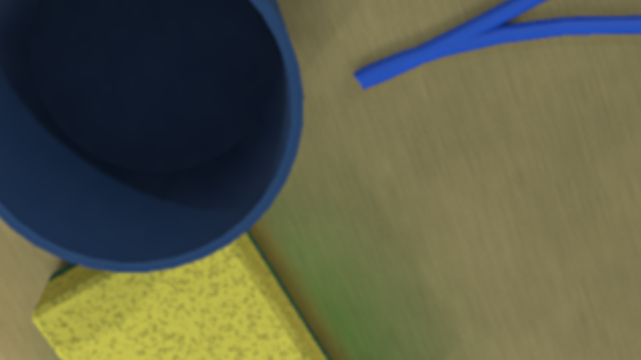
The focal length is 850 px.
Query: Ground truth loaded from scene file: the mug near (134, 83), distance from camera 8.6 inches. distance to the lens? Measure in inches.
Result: You said it's 8.6 inches.
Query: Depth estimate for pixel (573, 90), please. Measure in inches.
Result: The depth is 9.2 inches.
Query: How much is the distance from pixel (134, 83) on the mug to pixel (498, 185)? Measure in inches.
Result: Straight line: 4.1 inches.
